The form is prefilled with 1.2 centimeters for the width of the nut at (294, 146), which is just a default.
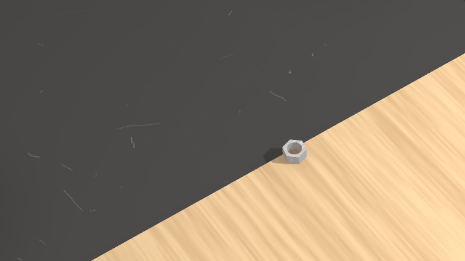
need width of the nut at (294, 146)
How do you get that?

Distance from the camera ≈ 59.7 cm
Opposite edges: (283, 151), (306, 151)
Span in the image = 306 − 283 = 23 px
Focal length ≈ 1320 px
True span = distance from the camera × span in the image ÷ focal length = 59.7 × 23 ÷ 1320 = 1.0 cm
